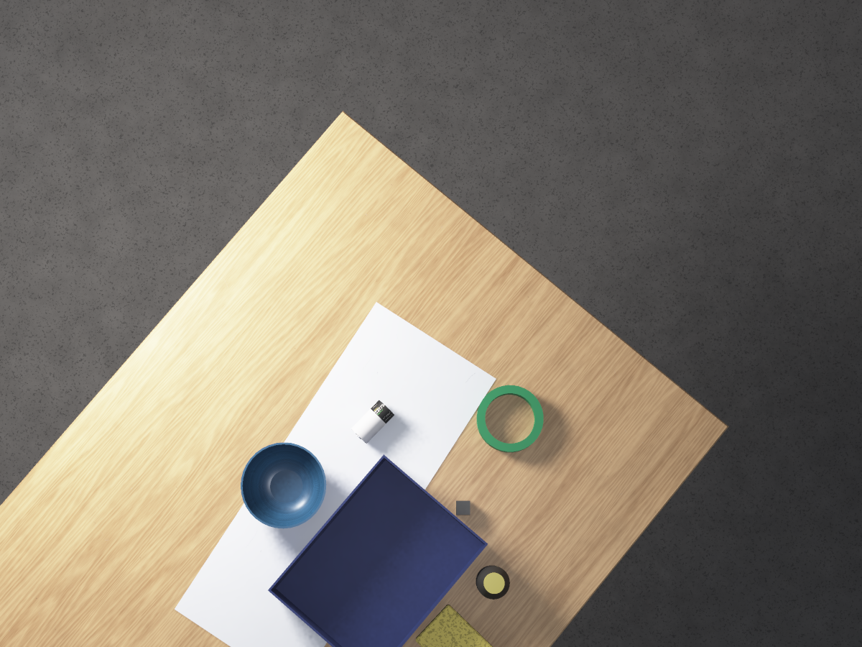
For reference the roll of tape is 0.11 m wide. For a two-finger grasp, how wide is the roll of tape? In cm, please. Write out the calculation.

True size = 11.0 cm (as stated)
There's nothing to calculate: the width is 11.0 cm.
